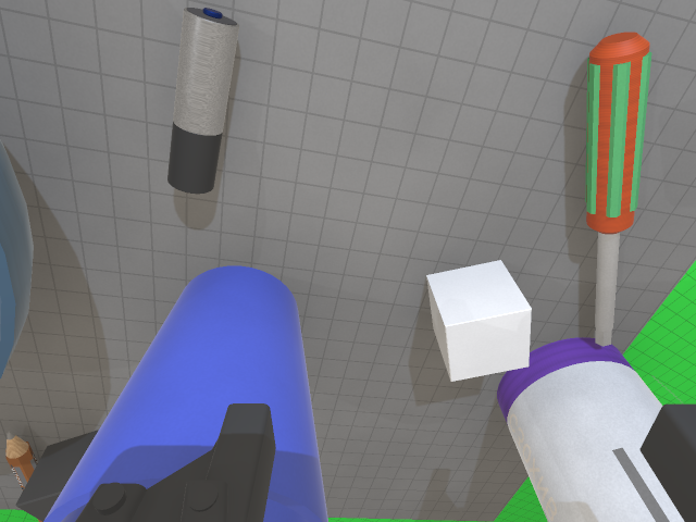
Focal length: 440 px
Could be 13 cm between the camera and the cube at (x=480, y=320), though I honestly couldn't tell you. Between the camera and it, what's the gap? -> 15.5 cm
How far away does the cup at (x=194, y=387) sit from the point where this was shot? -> 11.4 cm
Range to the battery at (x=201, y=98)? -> 12.2 cm
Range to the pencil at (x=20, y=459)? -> 21.5 cm
